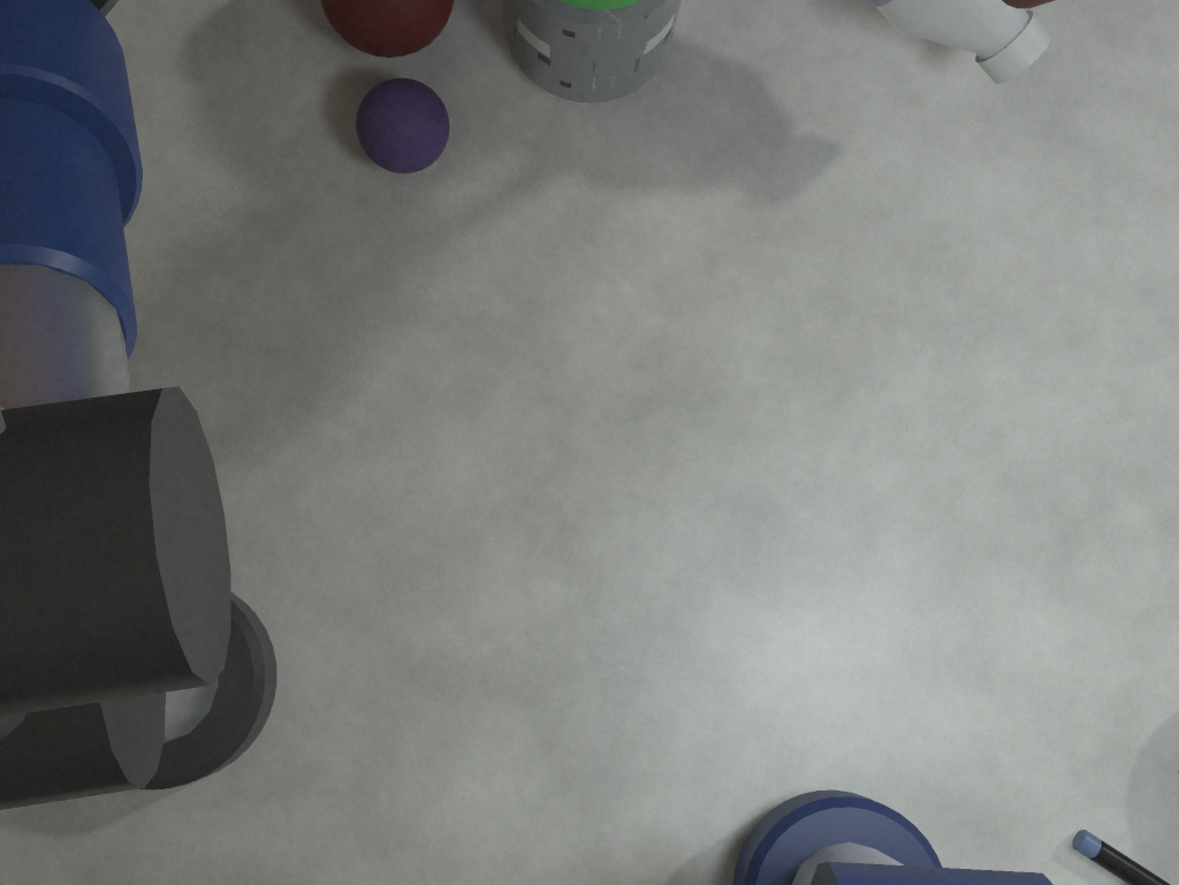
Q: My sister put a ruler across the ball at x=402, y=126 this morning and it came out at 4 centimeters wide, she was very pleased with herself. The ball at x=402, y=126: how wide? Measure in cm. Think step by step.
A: Actual span ≈ 4.0 cm (given)
There's nothing to calculate: the width is 4.0 cm.
